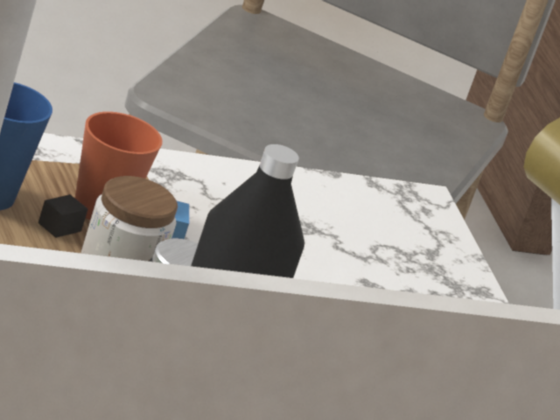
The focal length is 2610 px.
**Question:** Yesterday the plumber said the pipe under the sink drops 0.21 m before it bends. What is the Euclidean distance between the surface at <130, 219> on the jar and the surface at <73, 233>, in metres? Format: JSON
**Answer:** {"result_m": 0.14}

